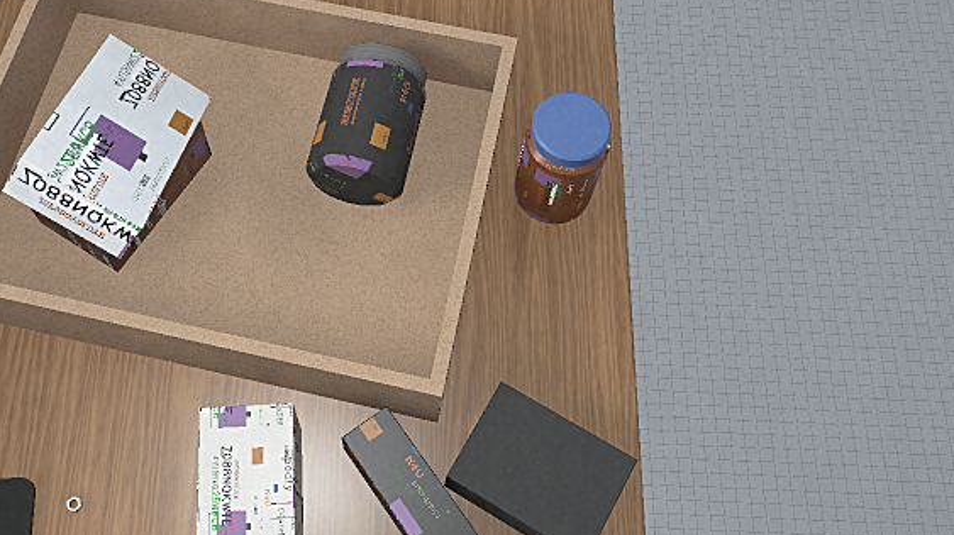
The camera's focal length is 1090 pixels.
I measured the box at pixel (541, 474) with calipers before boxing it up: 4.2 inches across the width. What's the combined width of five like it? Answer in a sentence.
That comes to 21 inches.
